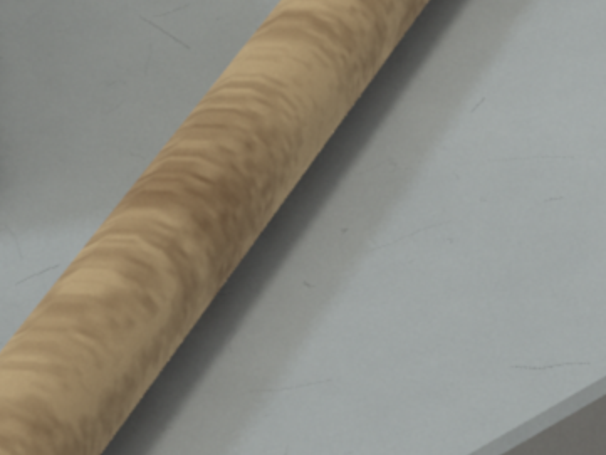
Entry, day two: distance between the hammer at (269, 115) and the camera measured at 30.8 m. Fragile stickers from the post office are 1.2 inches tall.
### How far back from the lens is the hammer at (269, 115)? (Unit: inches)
30.8 m can't be right. It looks like about 30.8 inches.

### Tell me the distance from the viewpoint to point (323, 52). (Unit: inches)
I'd estimate 31.8 inches.

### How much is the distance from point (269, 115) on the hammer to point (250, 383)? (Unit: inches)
~2.8 inches

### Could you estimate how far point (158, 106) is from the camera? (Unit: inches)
33.5 inches from the camera.

